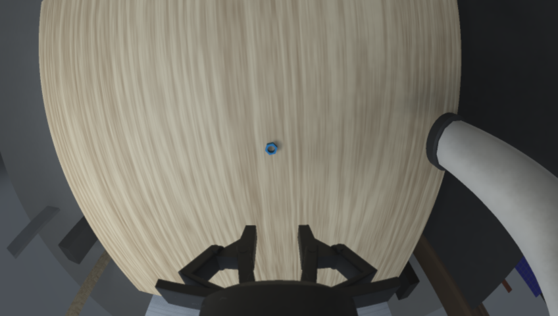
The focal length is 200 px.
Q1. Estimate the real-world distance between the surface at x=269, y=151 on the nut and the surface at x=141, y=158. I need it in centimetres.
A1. 18.5 centimetres

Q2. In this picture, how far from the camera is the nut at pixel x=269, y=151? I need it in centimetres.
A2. 23.9 centimetres

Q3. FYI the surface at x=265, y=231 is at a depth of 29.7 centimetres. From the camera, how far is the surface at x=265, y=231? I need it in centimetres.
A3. 29.7 centimetres

